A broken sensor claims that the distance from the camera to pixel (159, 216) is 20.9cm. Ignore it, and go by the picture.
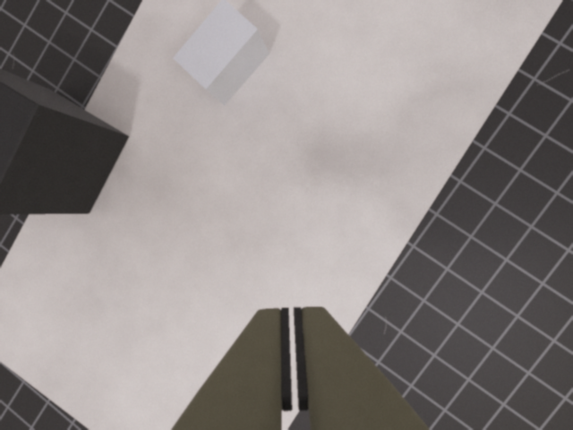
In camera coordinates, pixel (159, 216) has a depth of 23.8cm.
